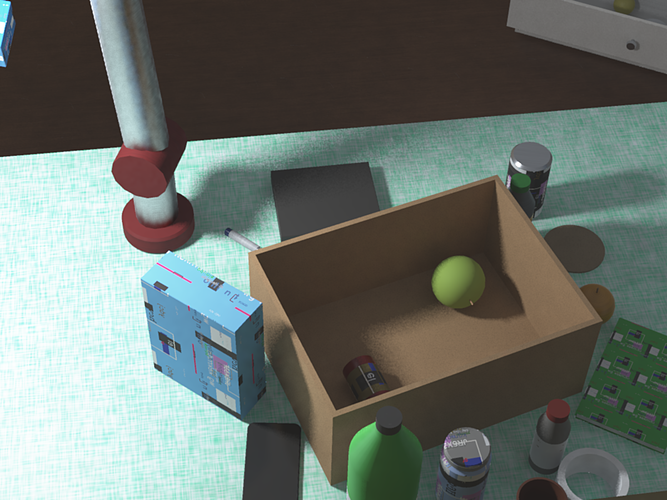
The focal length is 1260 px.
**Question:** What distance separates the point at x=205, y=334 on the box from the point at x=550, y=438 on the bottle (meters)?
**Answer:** about 0.48 m

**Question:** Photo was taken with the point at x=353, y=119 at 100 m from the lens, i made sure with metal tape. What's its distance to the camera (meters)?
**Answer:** About 3.57 m, going by the photo. Is 100 m a typo?

